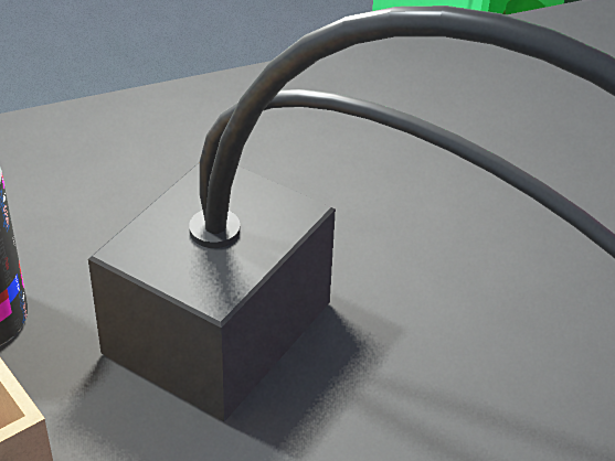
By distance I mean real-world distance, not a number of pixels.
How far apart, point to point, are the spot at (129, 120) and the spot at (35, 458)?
~40.1 cm

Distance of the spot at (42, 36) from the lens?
~261.6 cm

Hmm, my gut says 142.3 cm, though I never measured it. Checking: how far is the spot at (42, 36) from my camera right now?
~261.6 cm

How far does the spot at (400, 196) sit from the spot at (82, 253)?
~23.1 cm

